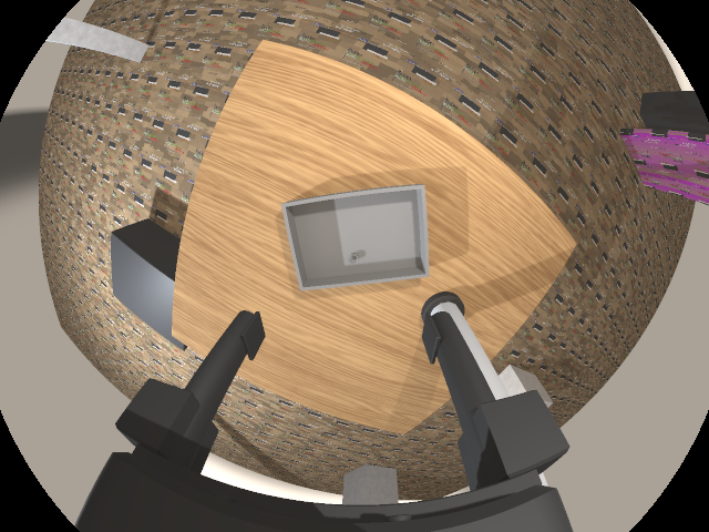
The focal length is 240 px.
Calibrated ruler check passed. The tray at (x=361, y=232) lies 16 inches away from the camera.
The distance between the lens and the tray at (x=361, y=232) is 16 inches.
